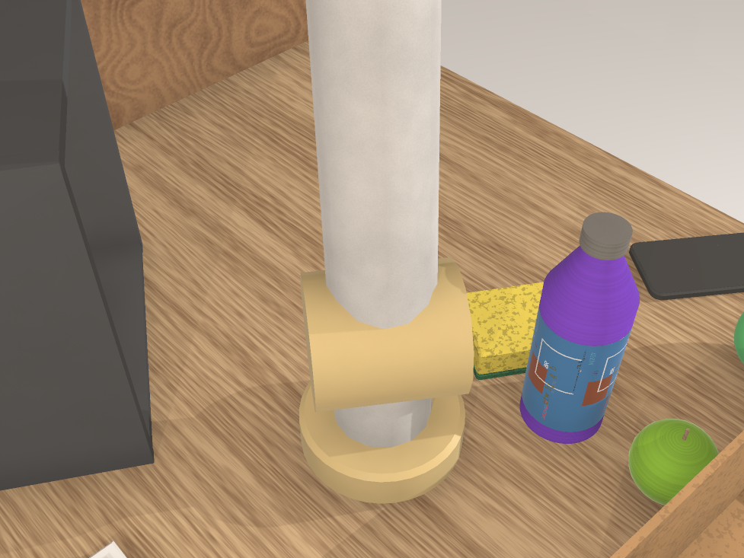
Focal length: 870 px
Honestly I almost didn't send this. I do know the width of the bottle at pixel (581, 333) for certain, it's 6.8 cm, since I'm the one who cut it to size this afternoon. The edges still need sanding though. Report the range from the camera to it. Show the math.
Actual size = 6.8 cm (your figure)
Edges: (538, 313), (626, 341)
Size in pixels = √((626 - 538)² + (341 - 313)²) = 92 px
Depth = focal length · actual size / size in pixels = 870 · 6.8 / 92 = 64.3 cm
